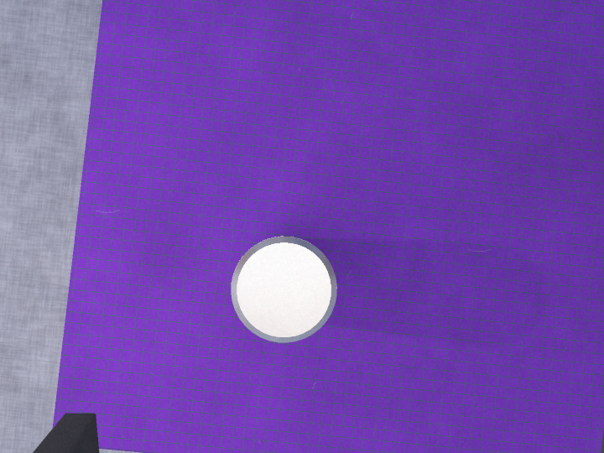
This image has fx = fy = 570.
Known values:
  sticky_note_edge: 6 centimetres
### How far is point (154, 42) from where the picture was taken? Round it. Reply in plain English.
Roughly 47 centimetres.

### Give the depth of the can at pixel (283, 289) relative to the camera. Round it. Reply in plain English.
Around 35 centimetres.

